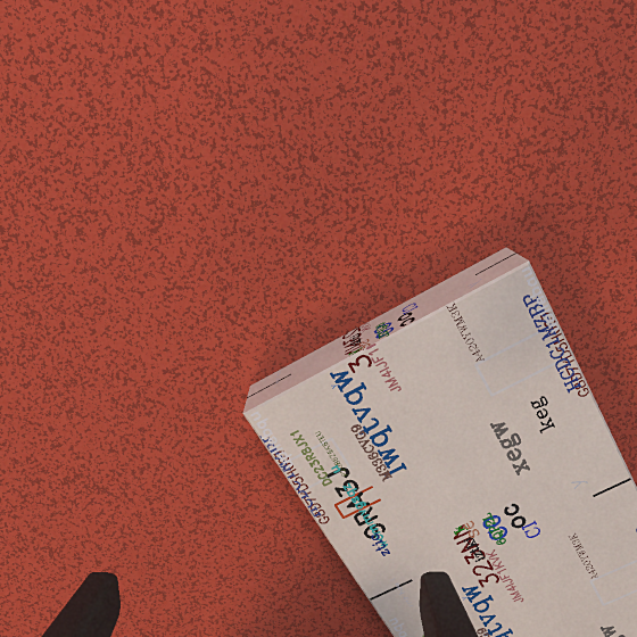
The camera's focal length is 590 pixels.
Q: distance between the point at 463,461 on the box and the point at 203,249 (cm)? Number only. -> 11.5
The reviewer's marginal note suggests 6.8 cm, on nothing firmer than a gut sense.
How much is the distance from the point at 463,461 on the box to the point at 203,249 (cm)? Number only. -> 11.5
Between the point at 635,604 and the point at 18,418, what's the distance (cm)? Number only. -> 24.1
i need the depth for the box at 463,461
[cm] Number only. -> 20.1
